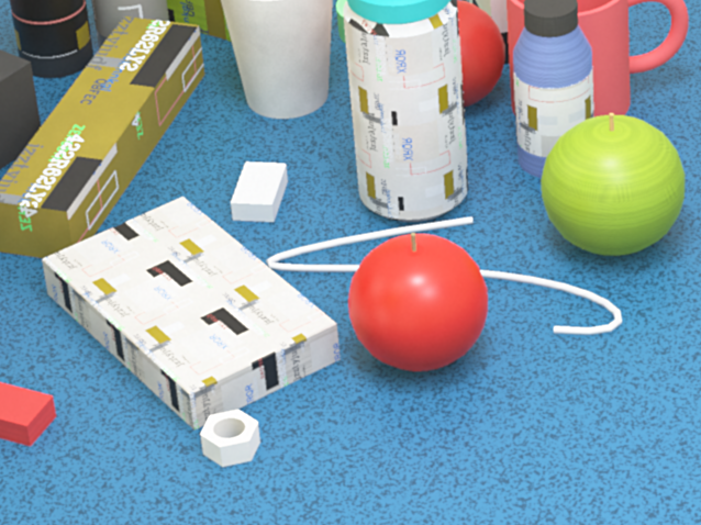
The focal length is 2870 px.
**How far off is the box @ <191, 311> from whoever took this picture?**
Approx. 1.51 m

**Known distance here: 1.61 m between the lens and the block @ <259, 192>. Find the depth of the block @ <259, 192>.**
1.61 m

